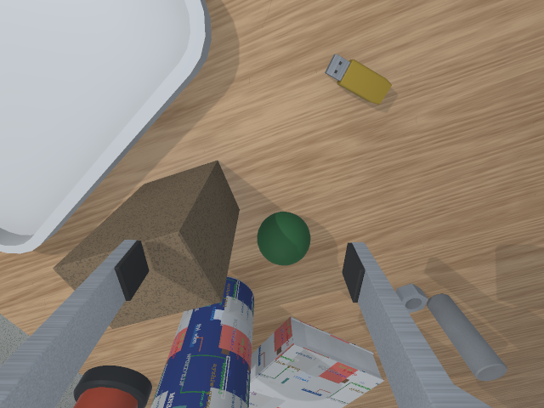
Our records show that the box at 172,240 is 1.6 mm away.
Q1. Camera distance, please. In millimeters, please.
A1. That 1.6 mm doesn't fit this picture. I'd estimate 105 mm.

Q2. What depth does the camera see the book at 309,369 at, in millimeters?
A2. 270 mm.

